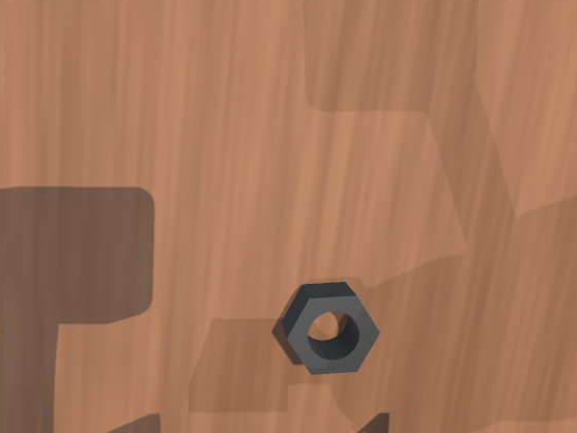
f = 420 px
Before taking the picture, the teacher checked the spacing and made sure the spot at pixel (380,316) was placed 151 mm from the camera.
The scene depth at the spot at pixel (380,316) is 151 mm.
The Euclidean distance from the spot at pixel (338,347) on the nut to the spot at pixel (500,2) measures 120 mm.
